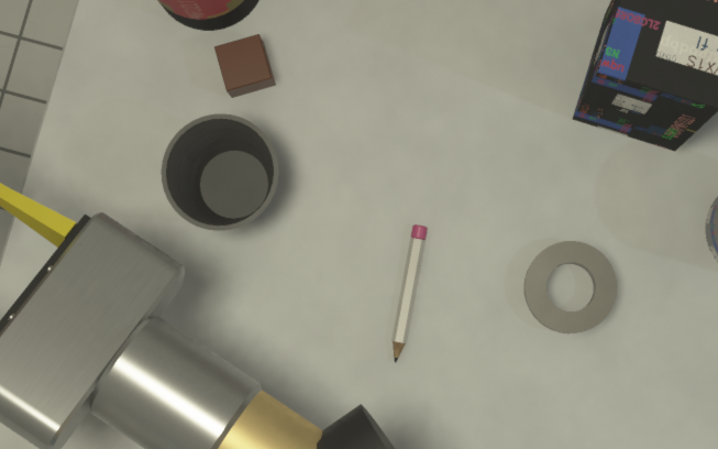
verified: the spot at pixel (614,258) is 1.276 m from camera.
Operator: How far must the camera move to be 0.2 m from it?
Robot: 1.076 m.
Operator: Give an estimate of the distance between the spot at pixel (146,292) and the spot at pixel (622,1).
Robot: About 0.341 m.
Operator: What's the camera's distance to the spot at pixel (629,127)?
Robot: About 1.238 m.
